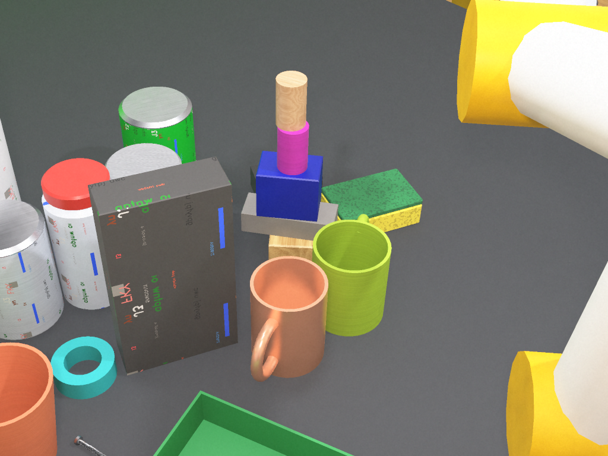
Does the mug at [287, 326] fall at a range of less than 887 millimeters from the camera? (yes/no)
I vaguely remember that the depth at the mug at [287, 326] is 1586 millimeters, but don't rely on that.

yes

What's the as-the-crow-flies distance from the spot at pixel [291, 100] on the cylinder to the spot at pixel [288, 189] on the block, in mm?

94

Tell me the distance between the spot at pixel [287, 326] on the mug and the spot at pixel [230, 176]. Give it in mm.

299

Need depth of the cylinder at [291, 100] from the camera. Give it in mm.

742

